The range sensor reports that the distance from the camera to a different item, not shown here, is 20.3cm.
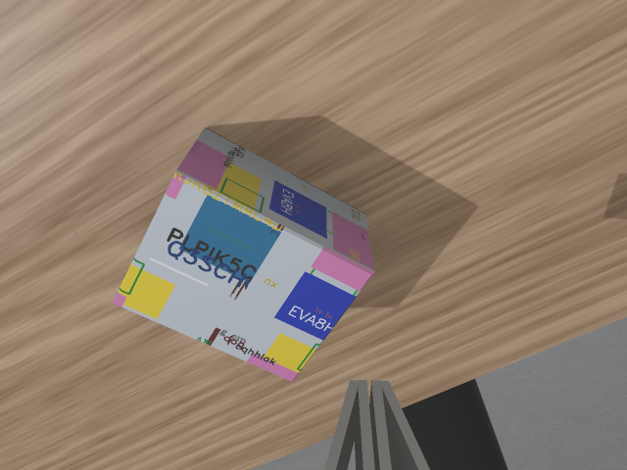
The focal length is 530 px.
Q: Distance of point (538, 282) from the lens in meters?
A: Roughly 0.214 m.
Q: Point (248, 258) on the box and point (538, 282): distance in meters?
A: About 0.124 m apart.
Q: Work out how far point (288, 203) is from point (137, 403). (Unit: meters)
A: ~0.141 m
